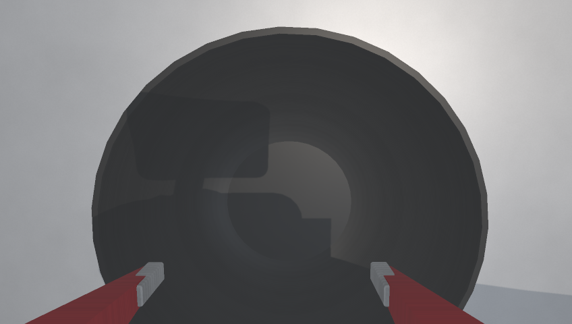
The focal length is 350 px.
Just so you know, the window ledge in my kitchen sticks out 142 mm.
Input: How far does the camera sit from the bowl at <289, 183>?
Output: Maybe 225 mm.
